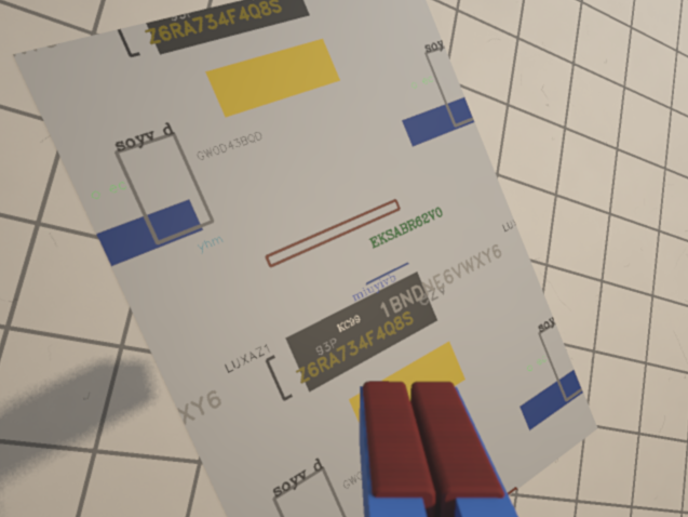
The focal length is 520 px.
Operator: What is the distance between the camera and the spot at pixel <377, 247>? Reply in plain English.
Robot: The camera is 272 millimeters from the spot at pixel <377, 247>.
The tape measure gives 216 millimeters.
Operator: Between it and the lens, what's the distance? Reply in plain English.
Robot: You said it's 216 millimeters.
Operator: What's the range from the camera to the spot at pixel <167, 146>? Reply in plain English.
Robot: Depth: 189 millimeters.
